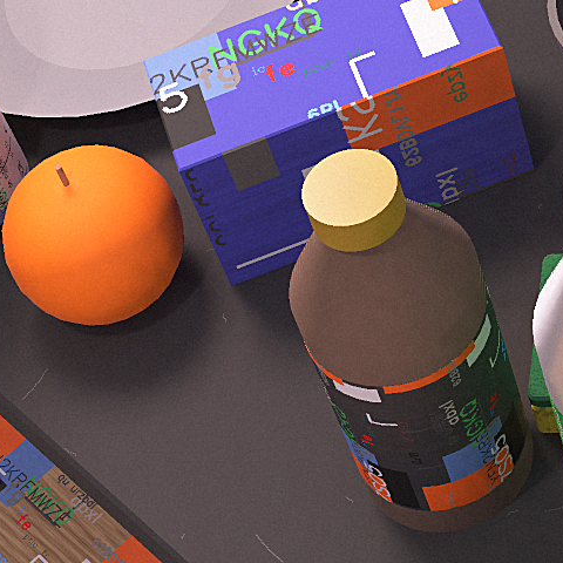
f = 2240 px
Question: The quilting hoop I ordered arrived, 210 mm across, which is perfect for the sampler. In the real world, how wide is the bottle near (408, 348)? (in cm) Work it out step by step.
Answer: Depth ≈ 72.8 cm
Opposite edges: (318, 374), (492, 304)
Size in pixels = sqrt((492 - 318)^2 + (374 - 304)^2) = 188 px
Real size = depth * size in pixels / focal length = 72.8 * 188 / 2240 = 6.1 cm
